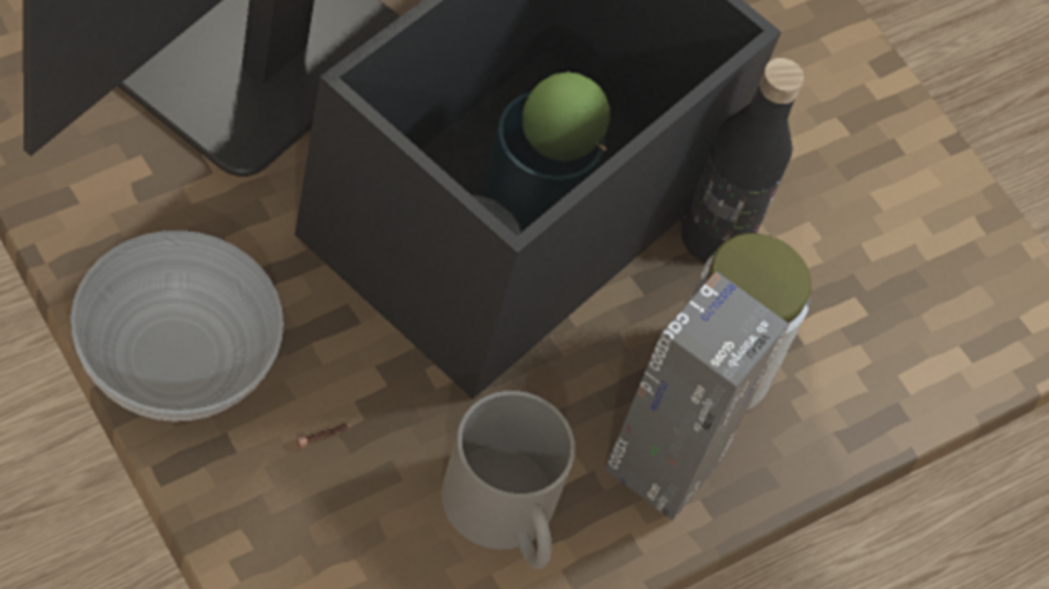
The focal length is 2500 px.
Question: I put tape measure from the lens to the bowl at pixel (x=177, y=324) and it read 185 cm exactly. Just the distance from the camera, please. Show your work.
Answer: Distance ≈ 185.0 cm (as stated)
There's nothing to calculate: the depth is 185.0 cm.
